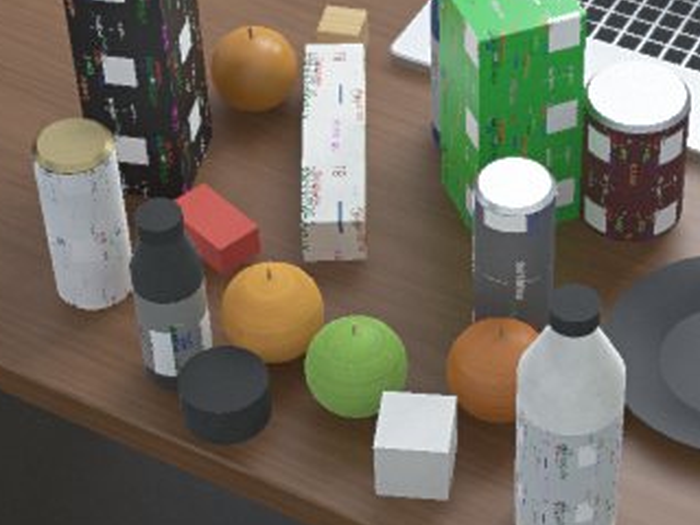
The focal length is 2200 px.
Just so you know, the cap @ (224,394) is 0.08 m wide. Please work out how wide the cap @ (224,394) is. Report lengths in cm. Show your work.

True span = 8.0 cm (from the question)
So the width is 8.0 cm.
